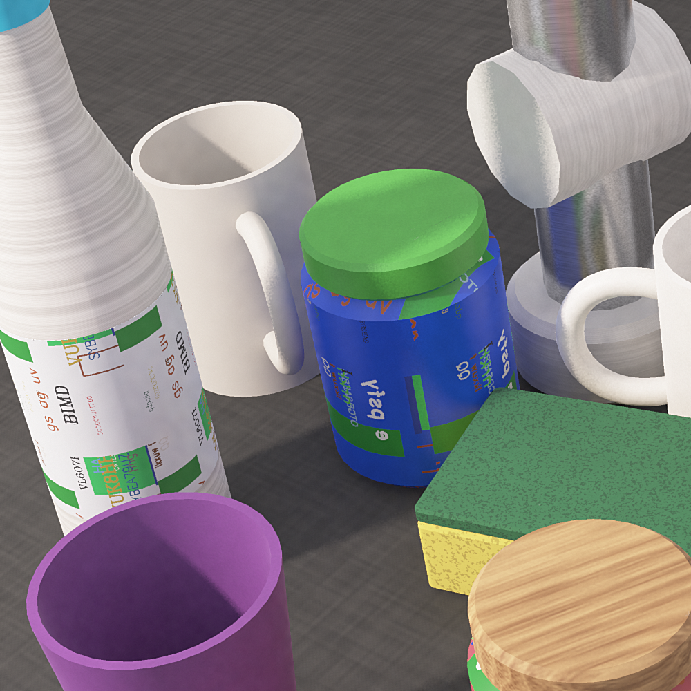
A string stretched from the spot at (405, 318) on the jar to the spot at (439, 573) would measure 9 cm.
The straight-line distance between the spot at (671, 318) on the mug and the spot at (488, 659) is 22 cm.
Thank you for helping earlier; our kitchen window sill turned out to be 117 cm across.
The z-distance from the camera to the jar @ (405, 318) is 66 cm.
